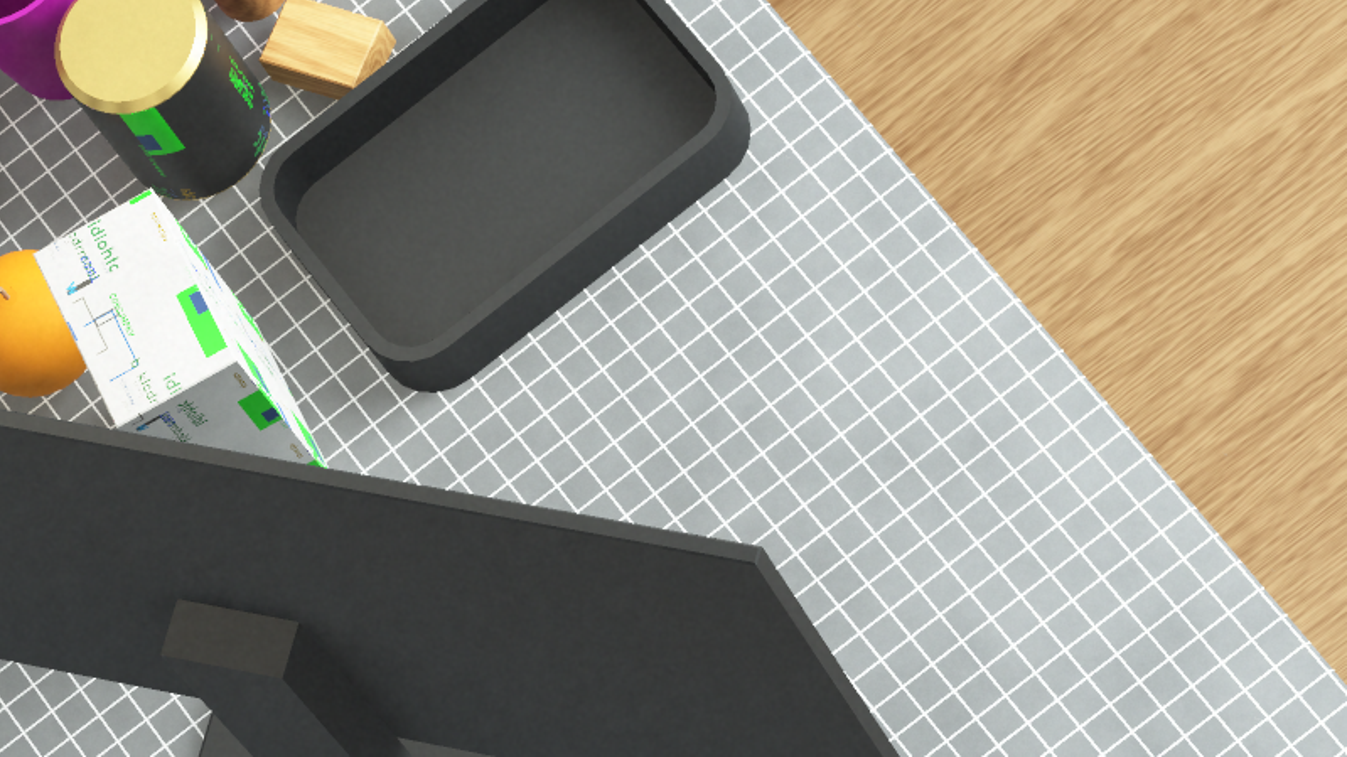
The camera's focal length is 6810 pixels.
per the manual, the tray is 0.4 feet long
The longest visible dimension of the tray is 0.4 feet.
